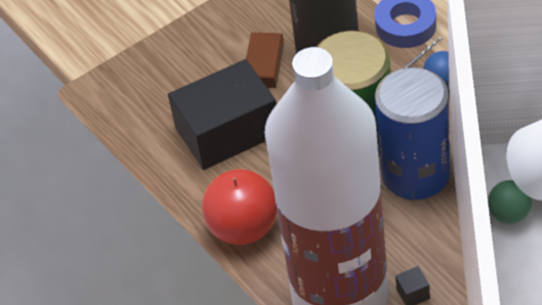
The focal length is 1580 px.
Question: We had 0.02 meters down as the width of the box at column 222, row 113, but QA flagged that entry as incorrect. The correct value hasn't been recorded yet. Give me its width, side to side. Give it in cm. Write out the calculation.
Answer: Distance from the camera ≈ 152.0 cm
Edge pixels: (179, 134), (269, 92)
Span in pixels = √((269 − 179)² + (134 − 92)²) = 99 px
Real span = distance from the camera × span in pixels ÷ focal length = 152.0 × 99 ÷ 1580 = 9.5 cm
